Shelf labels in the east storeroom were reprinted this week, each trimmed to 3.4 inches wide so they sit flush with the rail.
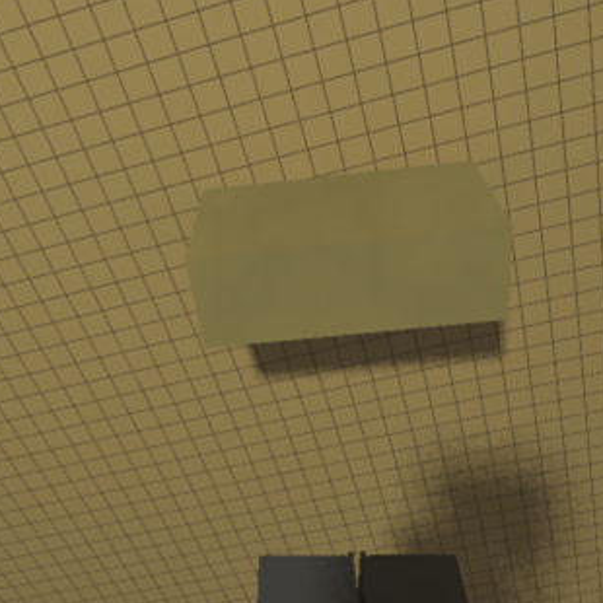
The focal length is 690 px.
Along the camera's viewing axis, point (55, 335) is 10.3 inches out.
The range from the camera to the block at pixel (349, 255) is 7.5 inches.
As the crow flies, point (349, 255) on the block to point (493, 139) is 2.8 inches.
